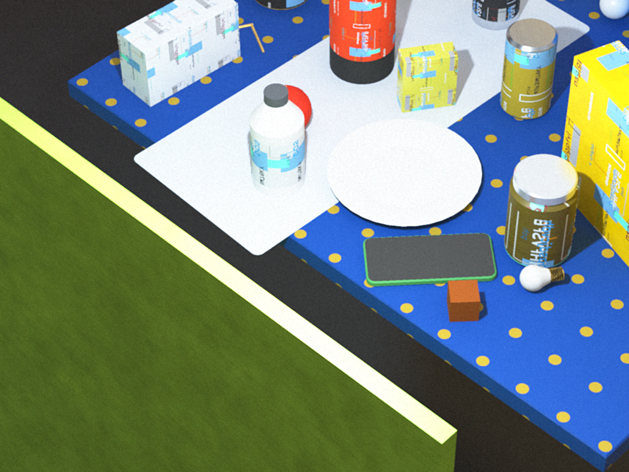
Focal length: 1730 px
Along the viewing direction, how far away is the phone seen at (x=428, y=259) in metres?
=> 2.07 m
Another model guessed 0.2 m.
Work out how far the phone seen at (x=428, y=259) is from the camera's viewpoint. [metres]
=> 2.07 m
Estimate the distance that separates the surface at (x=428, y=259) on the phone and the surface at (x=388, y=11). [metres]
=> 0.36 m
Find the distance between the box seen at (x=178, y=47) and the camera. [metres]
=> 2.25 m
